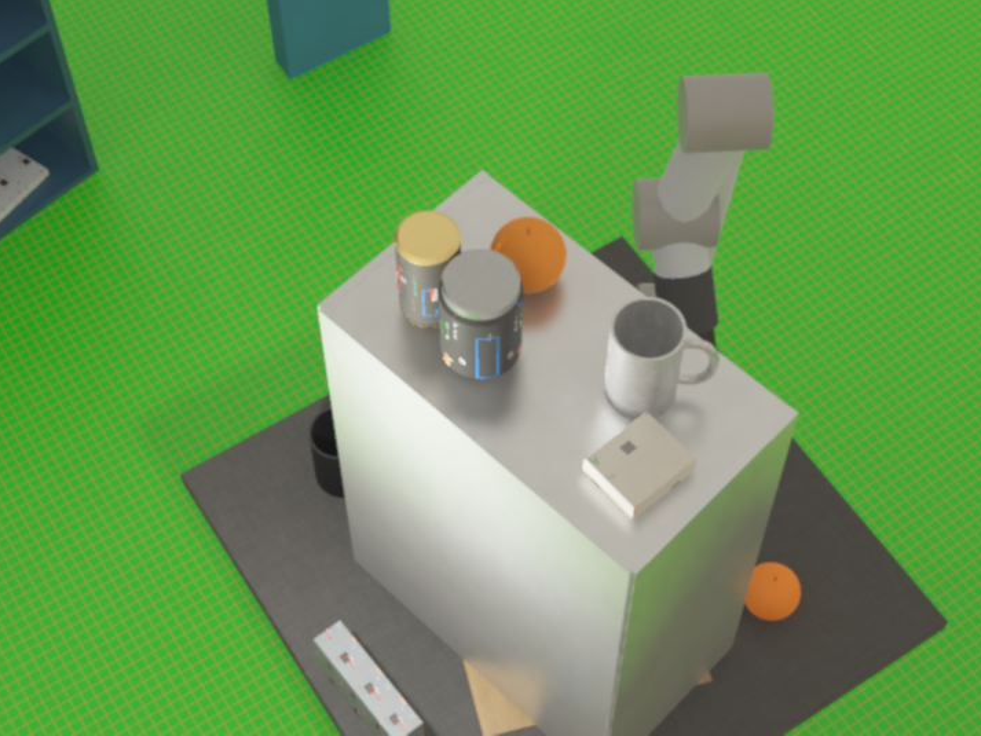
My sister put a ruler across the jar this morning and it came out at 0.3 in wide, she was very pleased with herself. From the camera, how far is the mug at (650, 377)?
5.7 feet

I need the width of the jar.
It looks closer to 0.3 feet, so I'd double-check that 0.3 in.

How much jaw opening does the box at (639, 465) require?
0.3 feet

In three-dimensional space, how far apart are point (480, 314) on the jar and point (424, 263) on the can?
0.3 feet

